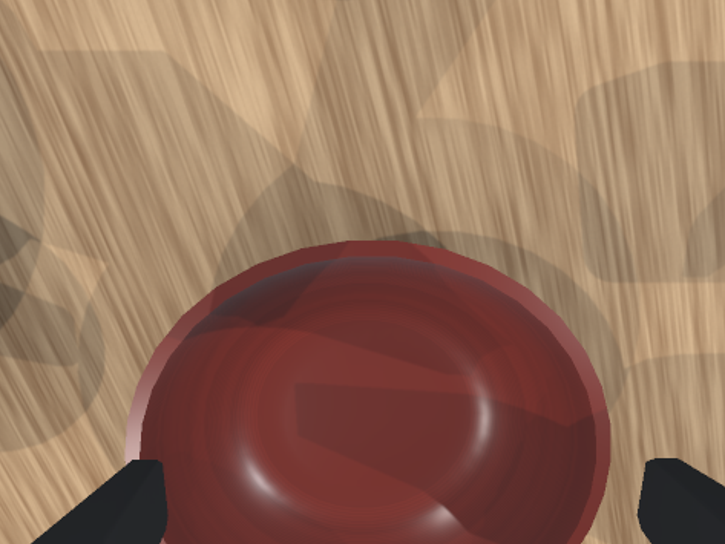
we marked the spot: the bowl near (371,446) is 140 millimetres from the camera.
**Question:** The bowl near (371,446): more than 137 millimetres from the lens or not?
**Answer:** yes

